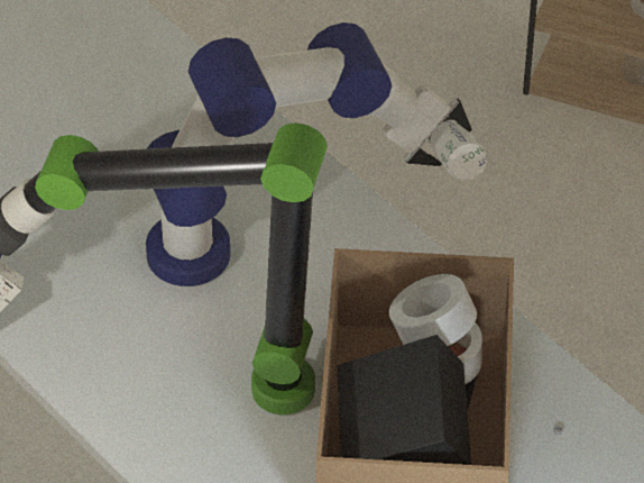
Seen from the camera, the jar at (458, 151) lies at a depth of 3.85m.
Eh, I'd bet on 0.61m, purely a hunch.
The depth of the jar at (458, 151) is 3.85m.
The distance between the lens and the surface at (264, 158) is 3.31m.
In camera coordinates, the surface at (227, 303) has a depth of 3.81m.
